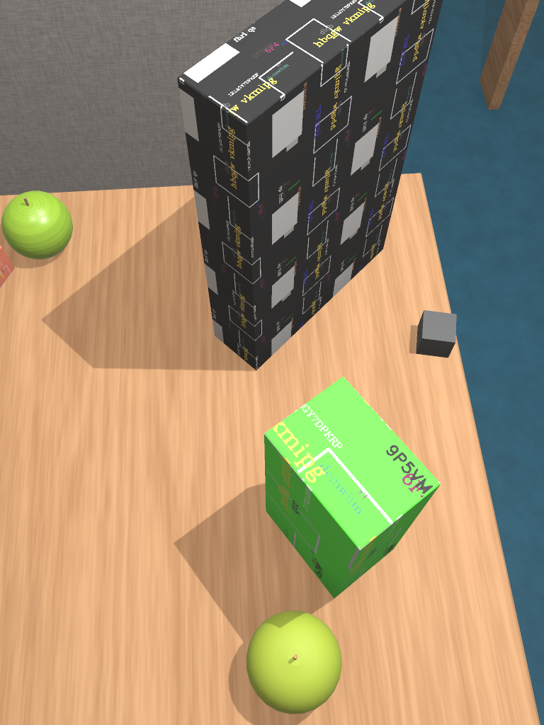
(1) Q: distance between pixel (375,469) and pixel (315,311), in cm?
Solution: Roughly 27.7cm
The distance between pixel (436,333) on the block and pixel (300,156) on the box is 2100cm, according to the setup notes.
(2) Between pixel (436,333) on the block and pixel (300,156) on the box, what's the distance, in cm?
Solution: About 24.7cm, going by the photo. Is 2100cm a typo?
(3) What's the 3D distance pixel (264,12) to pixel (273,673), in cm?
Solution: Roughly 85cm
